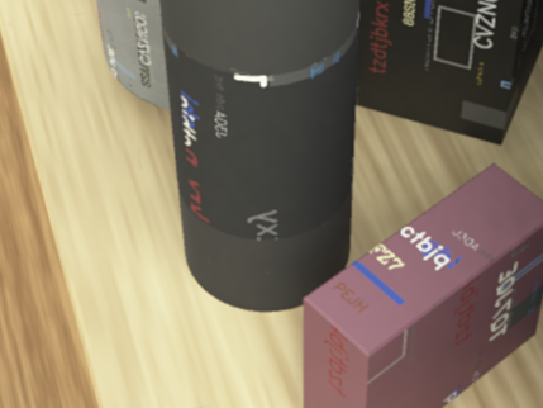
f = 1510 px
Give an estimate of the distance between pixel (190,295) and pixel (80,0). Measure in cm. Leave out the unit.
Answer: 16.3
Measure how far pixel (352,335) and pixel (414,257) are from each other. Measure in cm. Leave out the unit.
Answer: 3.5
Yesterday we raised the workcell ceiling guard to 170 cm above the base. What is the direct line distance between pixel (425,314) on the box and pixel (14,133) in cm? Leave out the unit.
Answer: 110.5
